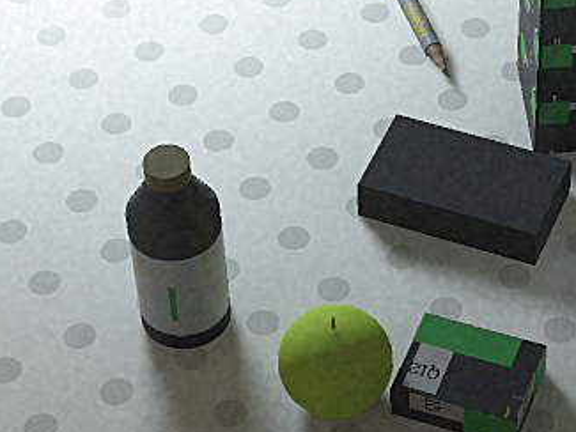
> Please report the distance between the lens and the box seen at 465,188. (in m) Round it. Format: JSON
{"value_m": 1.6}
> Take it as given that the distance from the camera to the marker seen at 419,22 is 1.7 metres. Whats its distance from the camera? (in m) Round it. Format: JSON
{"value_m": 1.7}
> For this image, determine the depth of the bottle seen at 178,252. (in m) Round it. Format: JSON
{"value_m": 1.4}
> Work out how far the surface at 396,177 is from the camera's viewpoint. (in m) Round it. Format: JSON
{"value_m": 1.6}
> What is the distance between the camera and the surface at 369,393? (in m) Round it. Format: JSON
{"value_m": 1.4}
